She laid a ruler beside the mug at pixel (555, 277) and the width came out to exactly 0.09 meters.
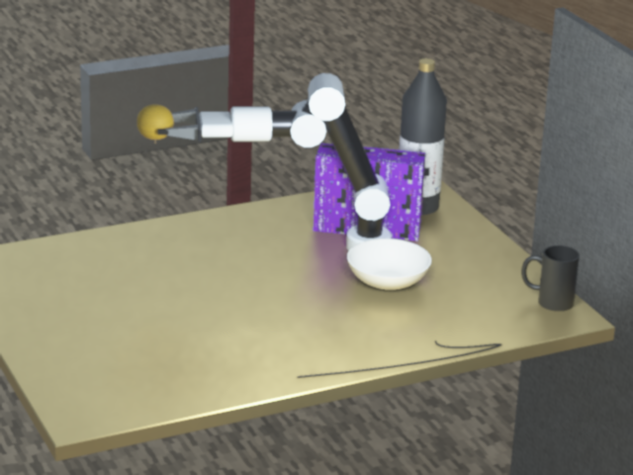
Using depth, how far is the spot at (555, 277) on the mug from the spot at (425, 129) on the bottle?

~0.4 meters

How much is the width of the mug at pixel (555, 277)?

0.09 meters

